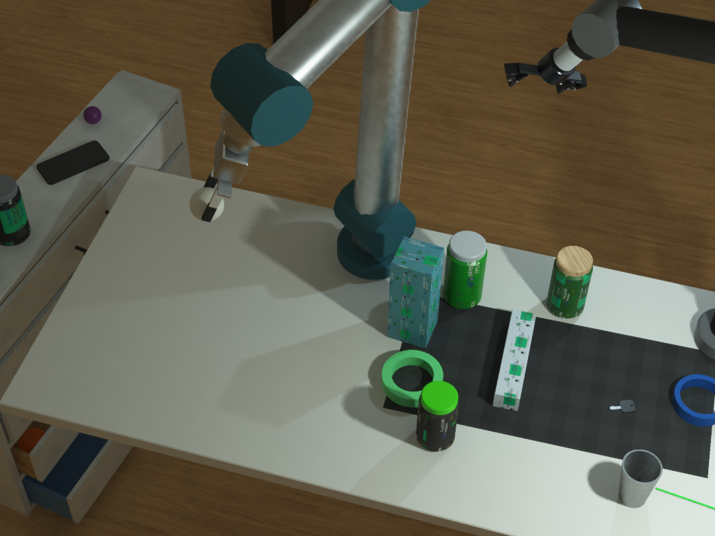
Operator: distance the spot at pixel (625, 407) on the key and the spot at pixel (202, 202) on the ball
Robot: 2.7 ft.
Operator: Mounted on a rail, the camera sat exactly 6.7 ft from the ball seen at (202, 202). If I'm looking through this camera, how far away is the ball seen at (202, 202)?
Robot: 6.7 ft.
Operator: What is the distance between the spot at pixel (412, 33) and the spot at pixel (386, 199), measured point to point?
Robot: 1.2 ft.
